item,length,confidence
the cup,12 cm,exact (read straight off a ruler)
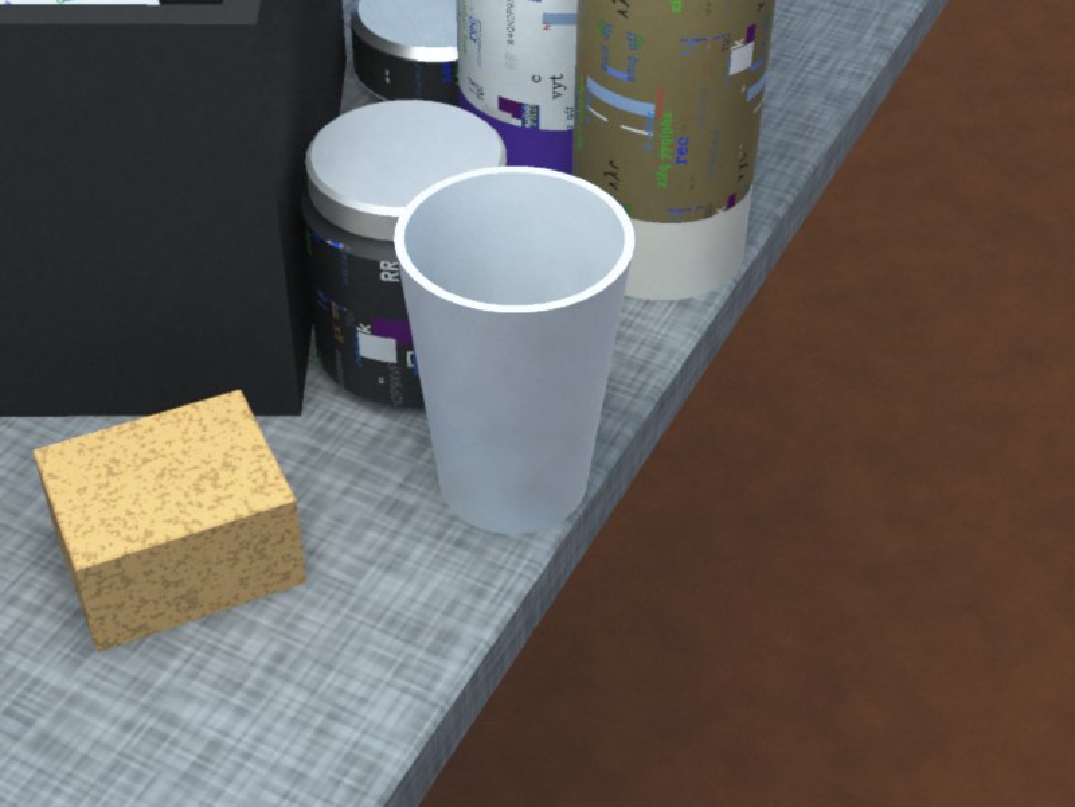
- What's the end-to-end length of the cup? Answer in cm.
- 12 cm
